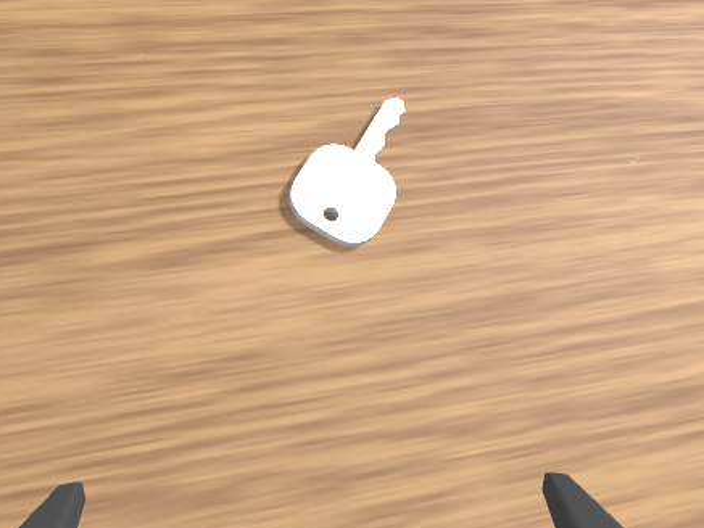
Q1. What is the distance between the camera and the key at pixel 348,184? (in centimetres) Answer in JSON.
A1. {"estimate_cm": 19.4}

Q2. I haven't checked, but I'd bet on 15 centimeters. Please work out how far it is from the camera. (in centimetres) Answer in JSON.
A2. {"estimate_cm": 19.4}

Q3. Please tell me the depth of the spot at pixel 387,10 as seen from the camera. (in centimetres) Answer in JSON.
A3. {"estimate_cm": 22.3}

